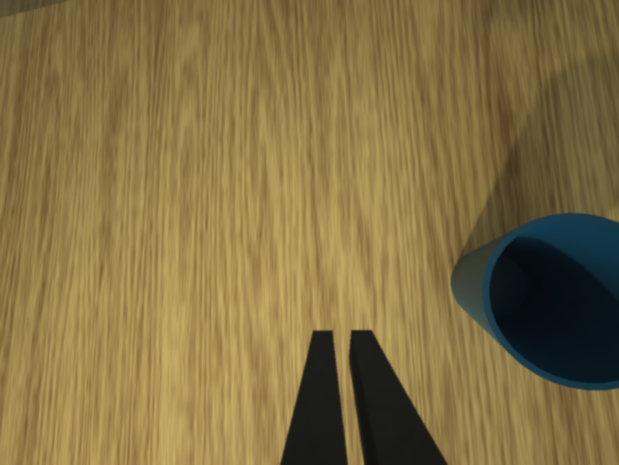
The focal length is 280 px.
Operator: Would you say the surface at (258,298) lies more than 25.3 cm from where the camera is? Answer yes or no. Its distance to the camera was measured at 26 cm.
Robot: Yes
